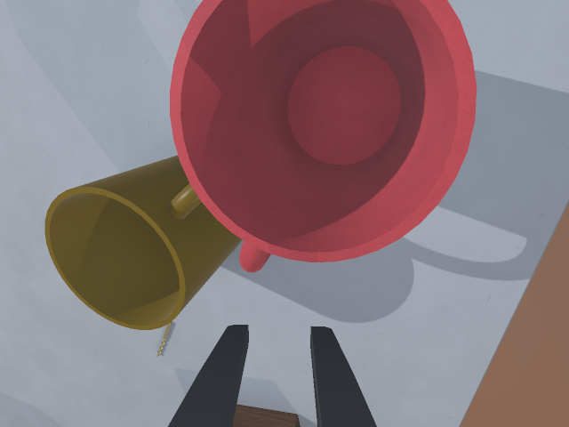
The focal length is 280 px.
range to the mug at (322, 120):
16 cm
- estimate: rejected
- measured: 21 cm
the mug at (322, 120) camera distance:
21 cm
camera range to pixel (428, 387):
28 cm
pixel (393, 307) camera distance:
26 cm
